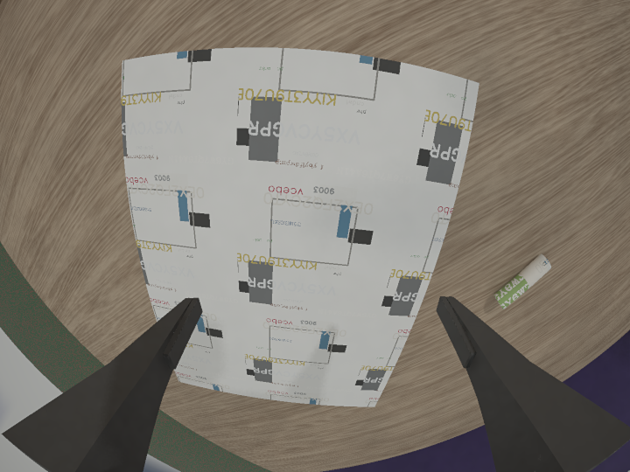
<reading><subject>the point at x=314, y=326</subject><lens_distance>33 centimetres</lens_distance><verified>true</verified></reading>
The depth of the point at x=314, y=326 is 33 centimetres.
